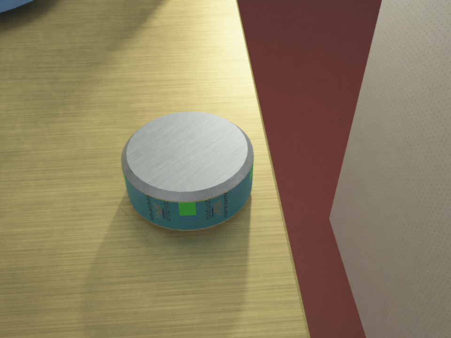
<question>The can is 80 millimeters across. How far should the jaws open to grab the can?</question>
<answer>80 millimeters</answer>
